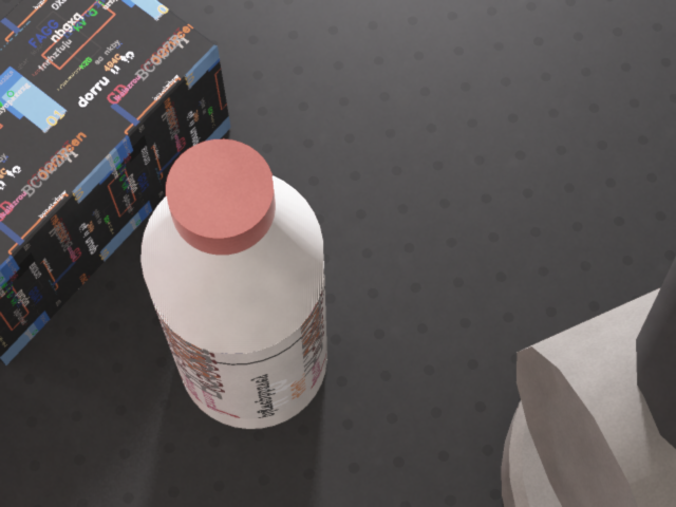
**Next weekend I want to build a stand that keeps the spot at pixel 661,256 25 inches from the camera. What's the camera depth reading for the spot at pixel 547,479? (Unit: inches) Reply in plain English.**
The scene depth at the spot at pixel 547,479 is 19.5 inches.

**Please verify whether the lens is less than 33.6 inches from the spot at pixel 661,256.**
Yes.

